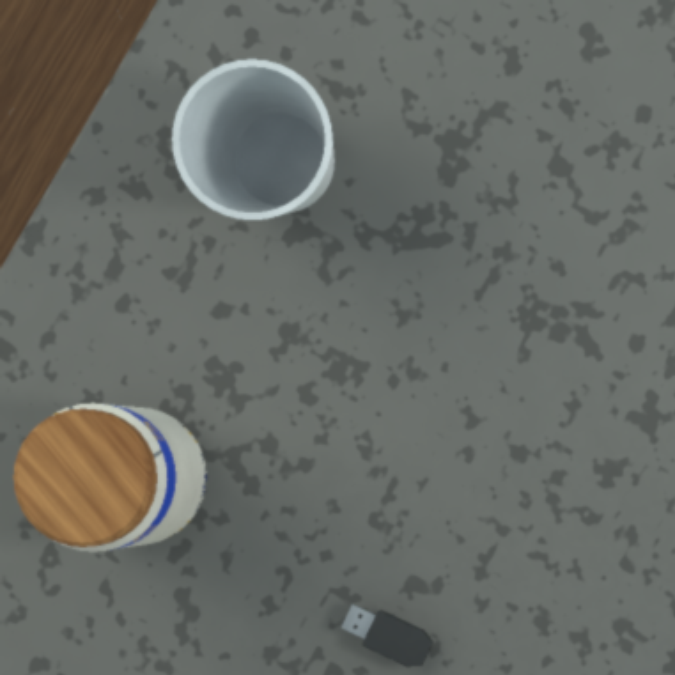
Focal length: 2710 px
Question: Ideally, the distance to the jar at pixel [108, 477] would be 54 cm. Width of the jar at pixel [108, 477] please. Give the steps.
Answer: Distance from the camera: about 111.9 cm
Opposite edges: (109, 406), (109, 548)
Apparent size = 548 - 406 = 142 px
Physical size = distance from the camera * apparent size / focal length = 111.9 * 142 / 2710 = 5.9 cm
